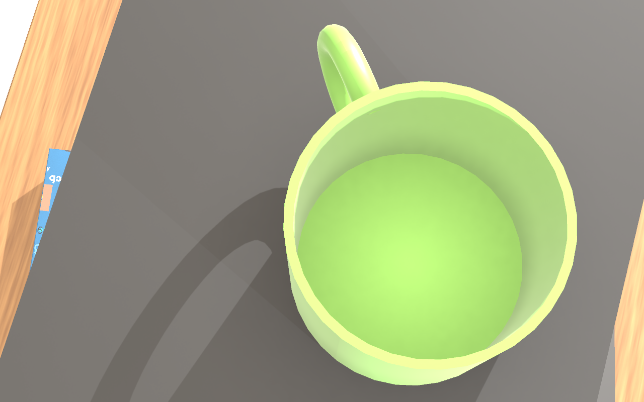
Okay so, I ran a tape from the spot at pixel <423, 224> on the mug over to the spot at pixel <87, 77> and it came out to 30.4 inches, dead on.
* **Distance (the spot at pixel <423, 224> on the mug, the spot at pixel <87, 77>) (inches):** 30.4
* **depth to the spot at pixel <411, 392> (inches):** 17
